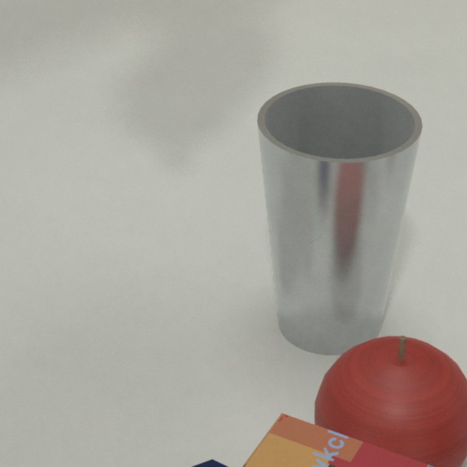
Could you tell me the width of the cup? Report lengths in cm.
5.8
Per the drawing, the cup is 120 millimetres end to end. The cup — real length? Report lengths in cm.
12
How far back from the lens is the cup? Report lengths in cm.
48.5
